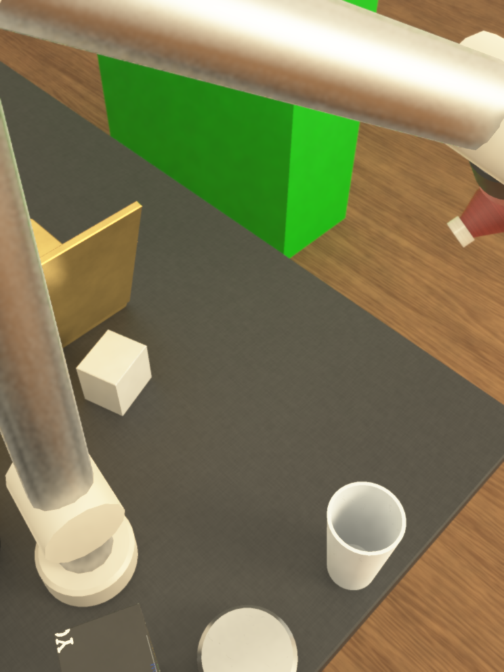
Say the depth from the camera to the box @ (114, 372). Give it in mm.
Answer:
The distance from the camera to the box @ (114, 372) is 754mm.
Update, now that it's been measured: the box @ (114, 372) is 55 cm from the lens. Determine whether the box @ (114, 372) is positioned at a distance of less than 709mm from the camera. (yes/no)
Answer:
yes
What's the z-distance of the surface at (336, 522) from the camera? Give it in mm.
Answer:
The camera is separated from the surface at (336, 522) by 475mm.
